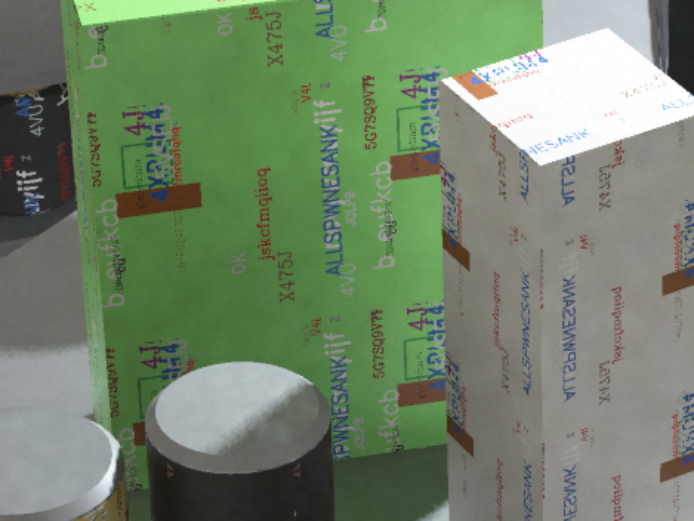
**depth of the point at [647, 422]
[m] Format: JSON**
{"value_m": 1.6}

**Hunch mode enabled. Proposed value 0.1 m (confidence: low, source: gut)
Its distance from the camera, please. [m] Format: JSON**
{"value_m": 1.6}

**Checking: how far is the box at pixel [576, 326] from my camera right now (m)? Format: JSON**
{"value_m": 1.5}

